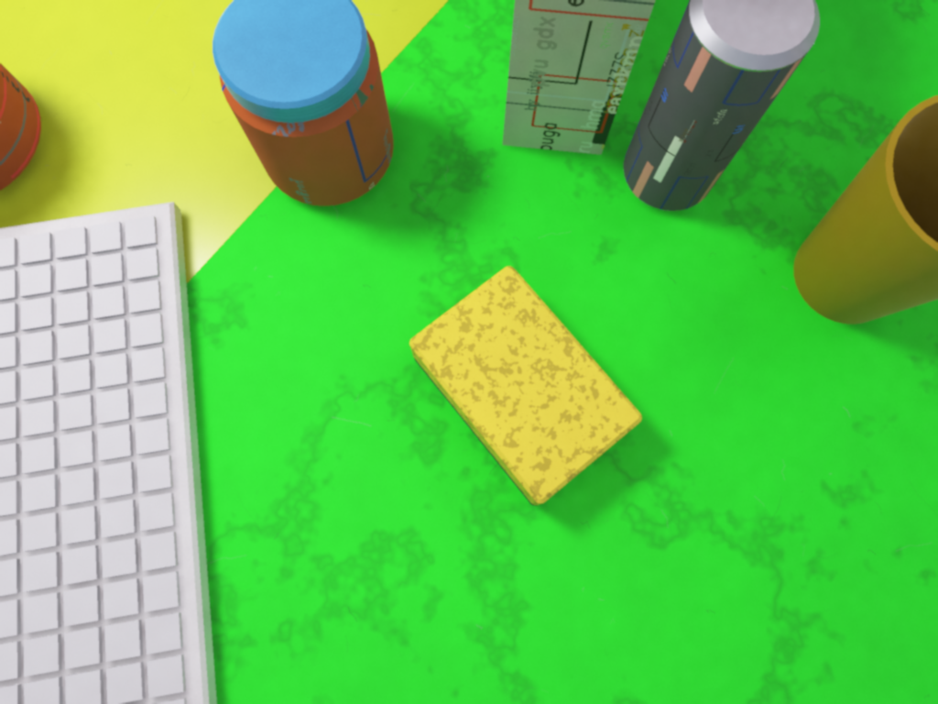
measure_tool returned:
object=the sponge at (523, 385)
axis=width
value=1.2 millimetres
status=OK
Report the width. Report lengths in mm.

About 69 millimetres, going by the photo. Is 1.2 millimetres a typo?

